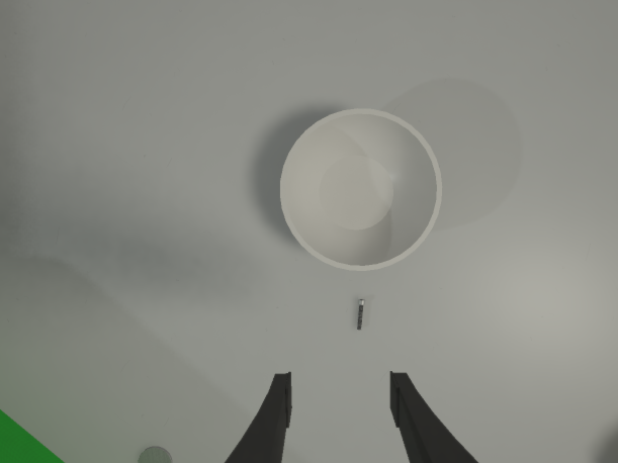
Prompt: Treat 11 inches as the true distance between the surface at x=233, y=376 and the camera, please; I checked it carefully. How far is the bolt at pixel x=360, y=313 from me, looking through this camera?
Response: 10.7 inches

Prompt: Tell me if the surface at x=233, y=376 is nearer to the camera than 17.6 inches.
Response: yes

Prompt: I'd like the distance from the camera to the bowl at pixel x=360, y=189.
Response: 10.6 inches

